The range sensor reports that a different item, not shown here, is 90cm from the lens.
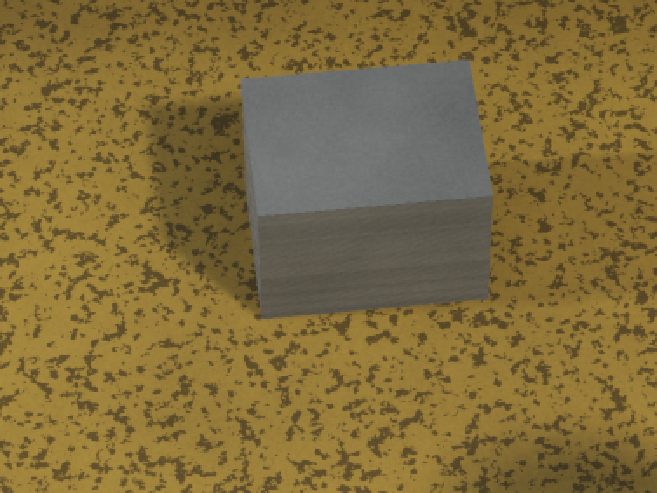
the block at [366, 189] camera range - 66cm.
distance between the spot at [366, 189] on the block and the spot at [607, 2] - 10cm.
